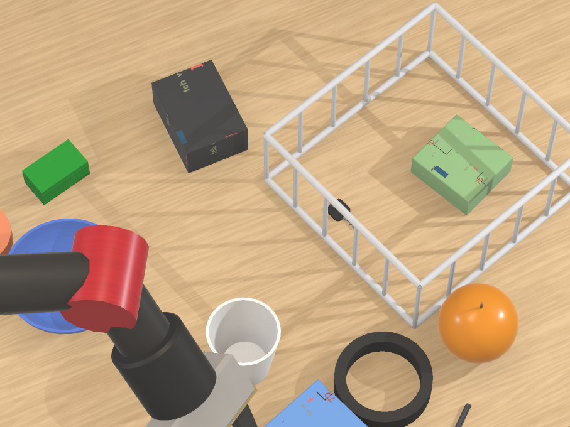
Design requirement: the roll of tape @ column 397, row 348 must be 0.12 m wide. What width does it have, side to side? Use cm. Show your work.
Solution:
Distance from the camera ≈ 213.3 cm
Edges: (349, 344), (421, 413)
Apparent span = √((421 − 349)² + (413 − 344)²) = 100 px
Focal length ≈ 2140 px
Real span = distance from the camera × apparent span / focal length = 213.3 × 100 / 2140 = 10.0 cm
